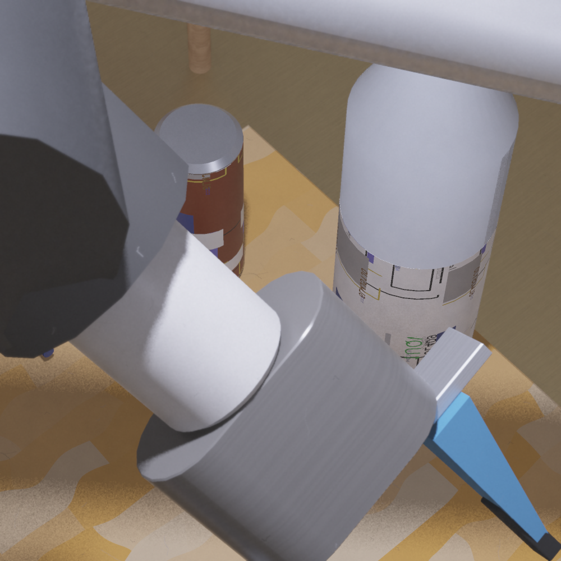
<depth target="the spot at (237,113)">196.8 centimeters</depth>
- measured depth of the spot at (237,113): 196.8 centimeters
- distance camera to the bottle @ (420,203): 81.5 centimeters
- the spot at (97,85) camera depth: 43.7 centimeters
